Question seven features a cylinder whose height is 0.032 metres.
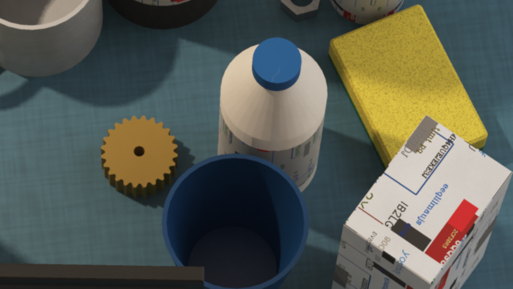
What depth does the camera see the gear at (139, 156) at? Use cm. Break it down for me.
True size: about 5.0 cm
Edge pixels: (101, 156), (177, 156)
Size in the image = 177 - 101 = 76 px
Focal length: about 2550 px
Distance from the camera = focal length * true size / size in the image = 2550 * 5.0 / 76 = 167.8 cm
